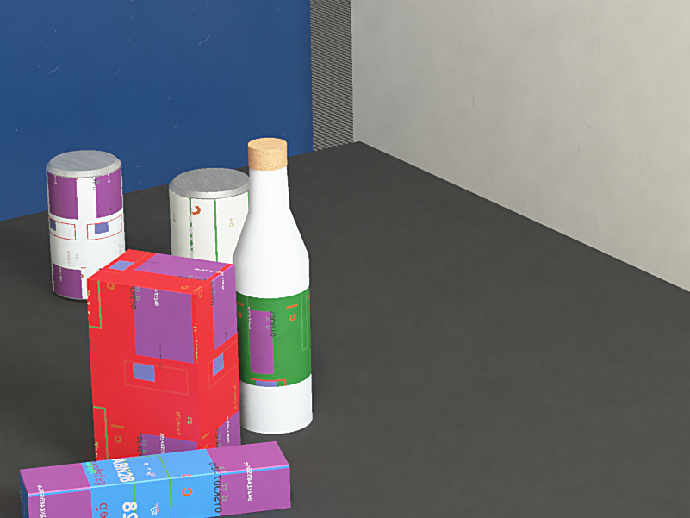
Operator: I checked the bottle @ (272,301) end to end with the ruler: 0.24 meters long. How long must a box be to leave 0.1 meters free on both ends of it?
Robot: 0.44 meters
